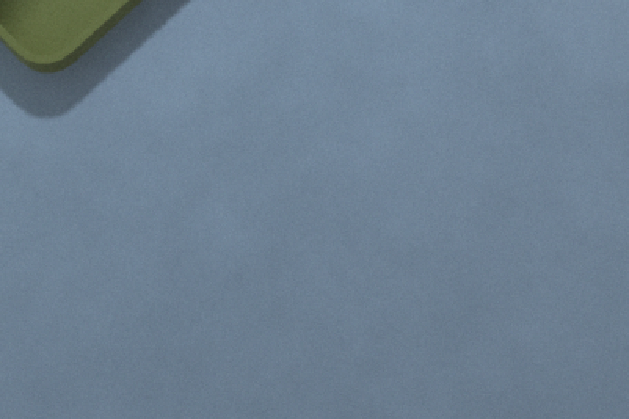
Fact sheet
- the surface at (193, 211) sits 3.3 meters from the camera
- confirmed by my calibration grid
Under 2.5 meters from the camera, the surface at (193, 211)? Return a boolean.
False
